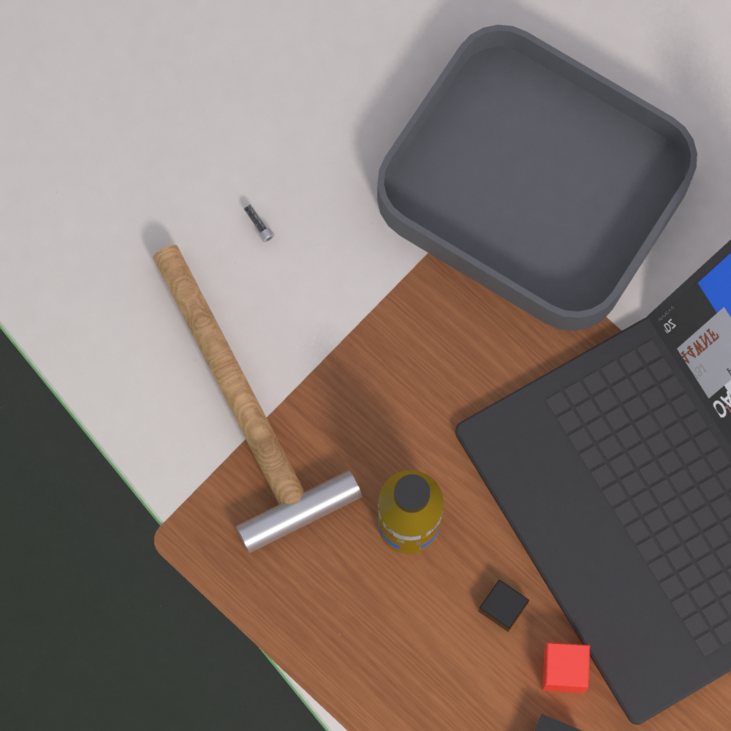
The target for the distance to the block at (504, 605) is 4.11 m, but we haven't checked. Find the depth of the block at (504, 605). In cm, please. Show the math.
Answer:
Actual size ≈ 3.2 cm
Edges: (488, 595), (518, 616)
Size in the image = √((518 - 488)² + (616 - 595)²) = 37 px
Focal length ≈ 2490 px
Depth = focal length × actual size / size in the image = 2490 × 3.2 / 37 = 215.4 cm
